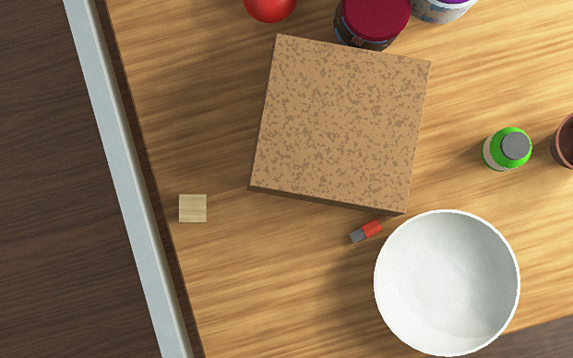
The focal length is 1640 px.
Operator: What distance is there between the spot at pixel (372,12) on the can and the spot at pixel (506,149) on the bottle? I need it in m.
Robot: Estimated: 0.2 m.
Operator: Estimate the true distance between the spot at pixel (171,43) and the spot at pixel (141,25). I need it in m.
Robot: I'd say 0.04 m.
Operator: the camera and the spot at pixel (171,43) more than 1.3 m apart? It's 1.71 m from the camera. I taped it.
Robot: Yes.
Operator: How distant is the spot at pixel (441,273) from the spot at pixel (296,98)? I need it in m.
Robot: I get 0.25 m.
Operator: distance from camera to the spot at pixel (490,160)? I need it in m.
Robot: 1.68 m.
